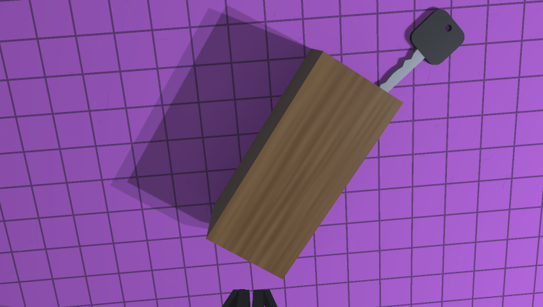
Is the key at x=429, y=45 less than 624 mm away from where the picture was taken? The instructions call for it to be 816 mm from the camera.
yes
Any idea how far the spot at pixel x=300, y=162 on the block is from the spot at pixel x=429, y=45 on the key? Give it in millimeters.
around 106 mm
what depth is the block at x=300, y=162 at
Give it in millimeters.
around 227 mm
